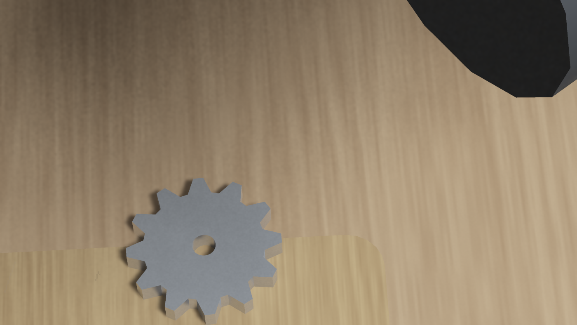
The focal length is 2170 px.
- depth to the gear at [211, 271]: 27.7 in
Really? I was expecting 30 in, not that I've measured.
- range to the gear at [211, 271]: 27.7 in
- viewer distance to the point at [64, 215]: 28.5 in
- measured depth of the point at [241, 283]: 27.6 in
